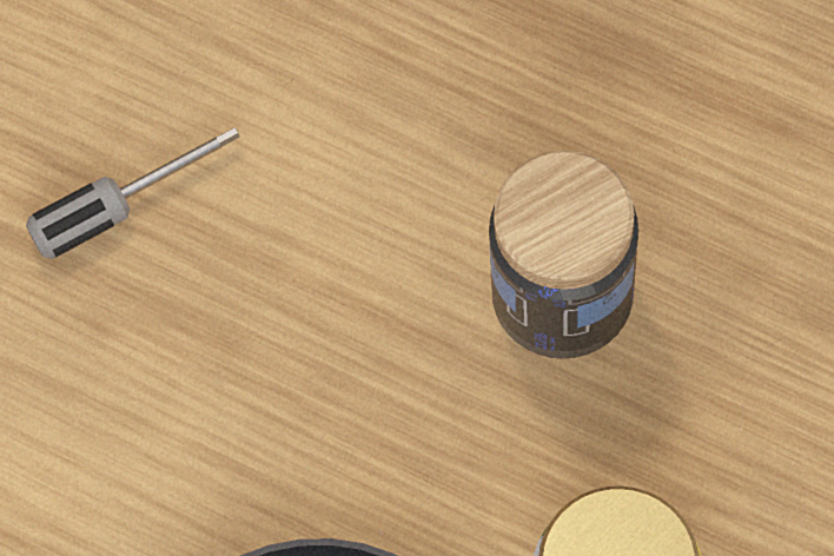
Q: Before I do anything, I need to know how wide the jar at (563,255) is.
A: 0.06m
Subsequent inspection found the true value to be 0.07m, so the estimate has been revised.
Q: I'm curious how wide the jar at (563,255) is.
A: 0.07m
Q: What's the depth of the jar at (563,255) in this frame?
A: 1.36m
